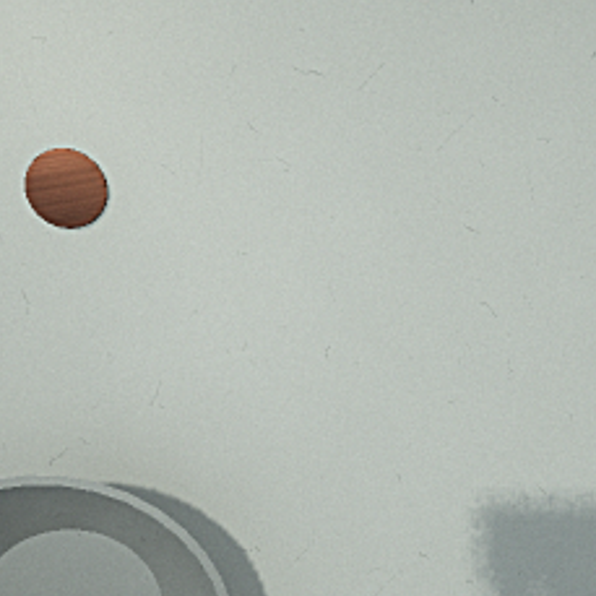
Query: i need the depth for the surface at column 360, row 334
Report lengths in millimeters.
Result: about 284 mm
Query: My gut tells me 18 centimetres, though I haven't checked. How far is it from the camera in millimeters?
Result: about 284 mm
